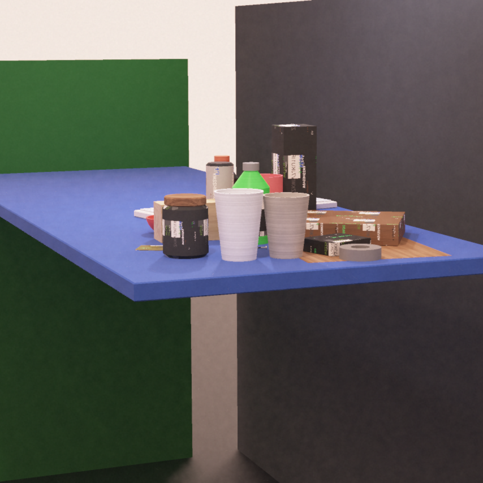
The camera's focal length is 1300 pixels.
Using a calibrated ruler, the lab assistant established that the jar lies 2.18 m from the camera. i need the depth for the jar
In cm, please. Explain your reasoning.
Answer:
Distance from the camera ≈ 218.0 cm (from the question)
No estimate is needed, so the answer is 218.0 cm.
